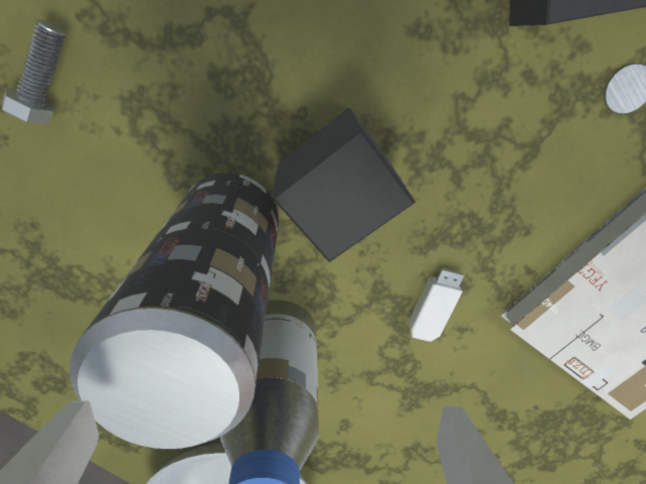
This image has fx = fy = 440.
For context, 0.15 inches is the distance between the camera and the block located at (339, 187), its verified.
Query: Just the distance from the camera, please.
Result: It looks closer to 7.2 inches, so I'd double-check that 0.15 inches.
